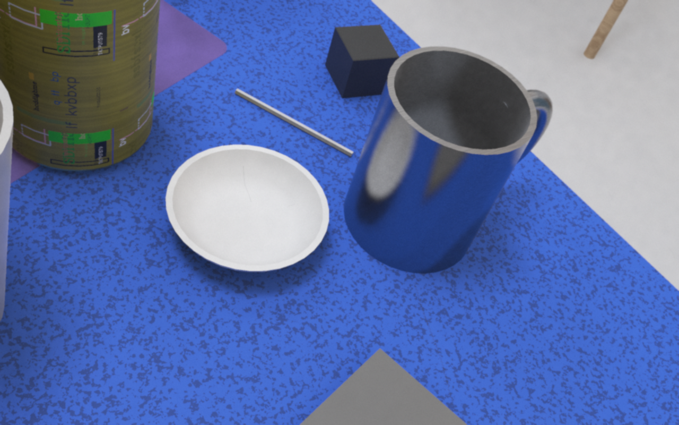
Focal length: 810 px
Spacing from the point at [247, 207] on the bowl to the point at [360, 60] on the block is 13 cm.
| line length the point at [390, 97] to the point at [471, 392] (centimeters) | 16 |
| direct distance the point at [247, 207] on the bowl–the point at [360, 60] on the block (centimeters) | 13 |
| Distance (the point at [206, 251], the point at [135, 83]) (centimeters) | 9 |
